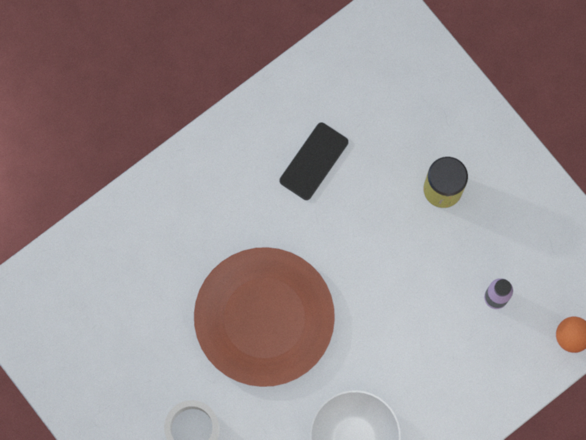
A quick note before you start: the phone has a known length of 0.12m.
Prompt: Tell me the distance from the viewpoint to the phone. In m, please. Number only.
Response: 2.86

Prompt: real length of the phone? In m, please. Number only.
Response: 0.12

